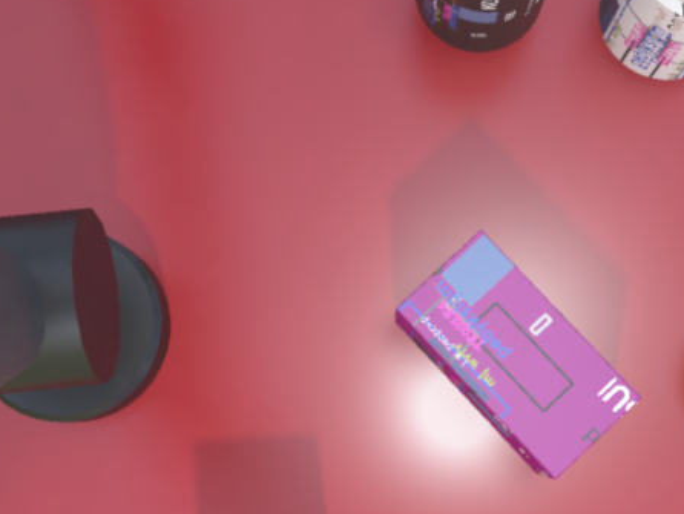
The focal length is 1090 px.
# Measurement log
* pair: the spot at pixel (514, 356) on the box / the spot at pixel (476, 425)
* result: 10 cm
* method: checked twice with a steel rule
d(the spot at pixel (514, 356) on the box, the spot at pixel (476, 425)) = 10 cm
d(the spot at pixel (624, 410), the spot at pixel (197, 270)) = 31 cm
